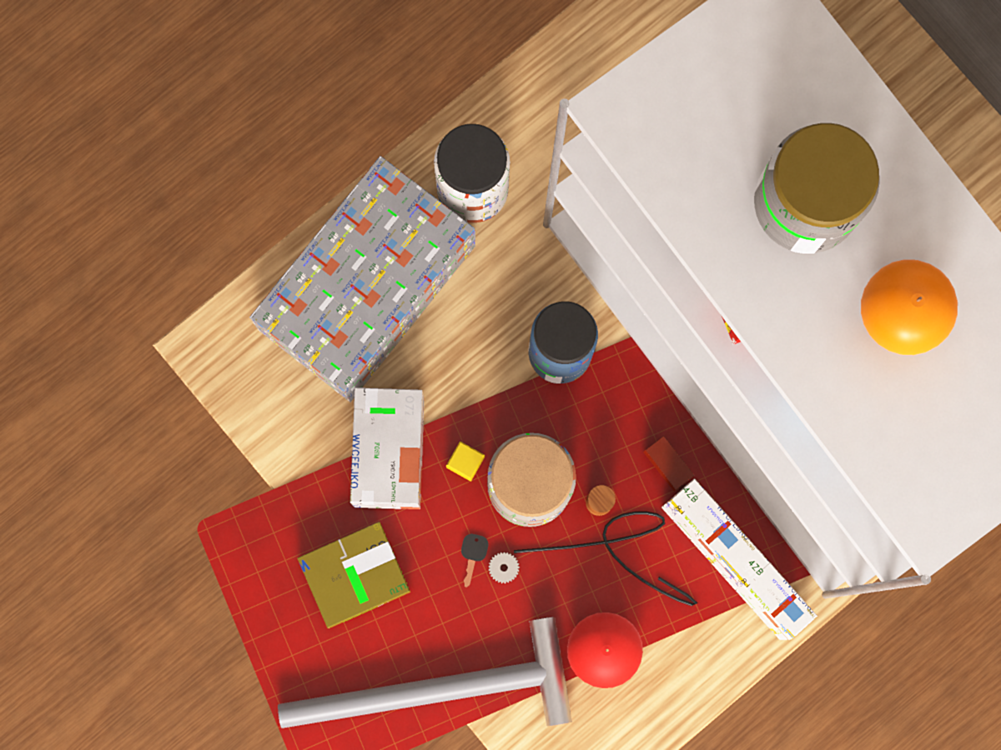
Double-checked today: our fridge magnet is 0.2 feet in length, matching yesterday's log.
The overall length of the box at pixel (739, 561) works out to 0.6 feet.
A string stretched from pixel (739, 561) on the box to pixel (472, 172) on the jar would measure 1.6 feet.
